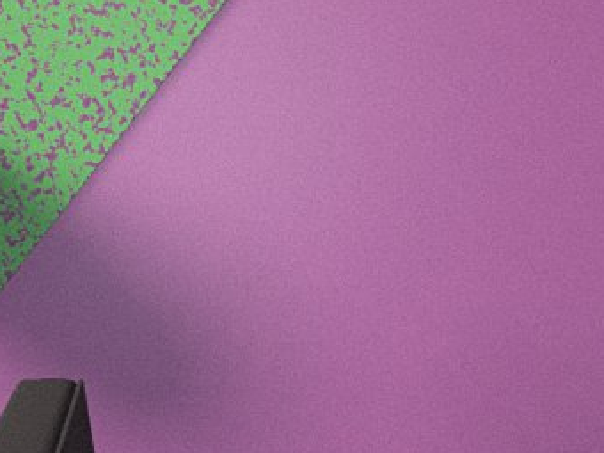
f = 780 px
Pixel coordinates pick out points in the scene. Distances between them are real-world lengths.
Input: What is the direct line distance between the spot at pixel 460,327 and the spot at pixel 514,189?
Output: About 43 mm.
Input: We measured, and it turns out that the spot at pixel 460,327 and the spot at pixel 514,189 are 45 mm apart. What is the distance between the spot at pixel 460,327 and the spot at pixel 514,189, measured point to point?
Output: 45 mm.
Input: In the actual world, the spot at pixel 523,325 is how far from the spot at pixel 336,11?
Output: About 106 mm.
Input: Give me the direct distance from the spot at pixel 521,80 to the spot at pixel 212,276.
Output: About 105 mm.
